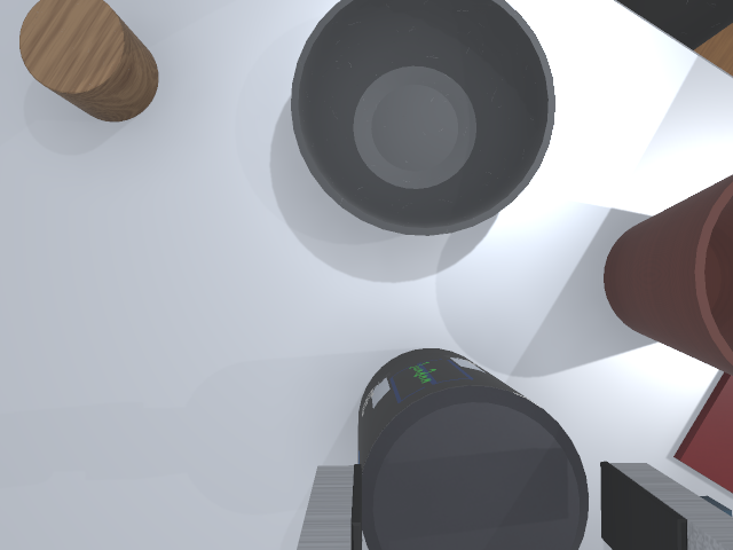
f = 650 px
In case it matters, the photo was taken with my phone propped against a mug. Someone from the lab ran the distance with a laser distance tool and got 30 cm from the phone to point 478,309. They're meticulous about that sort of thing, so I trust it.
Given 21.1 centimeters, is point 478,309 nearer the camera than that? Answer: nope
